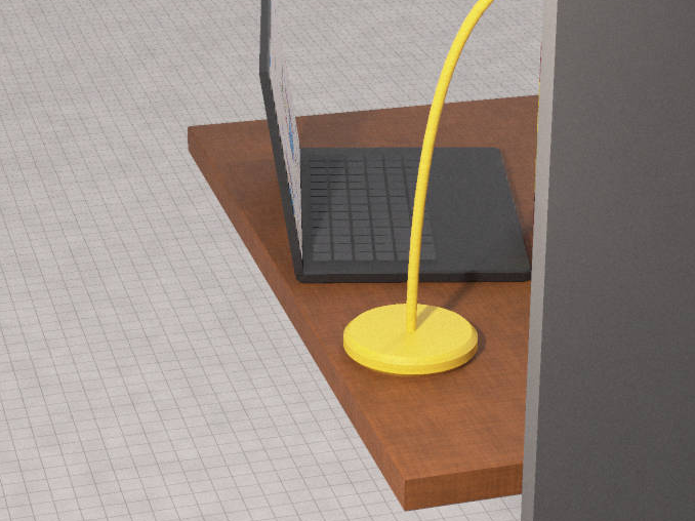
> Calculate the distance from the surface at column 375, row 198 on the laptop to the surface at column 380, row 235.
They're about 9 cm apart.
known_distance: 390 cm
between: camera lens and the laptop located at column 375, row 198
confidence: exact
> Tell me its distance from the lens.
390 cm.
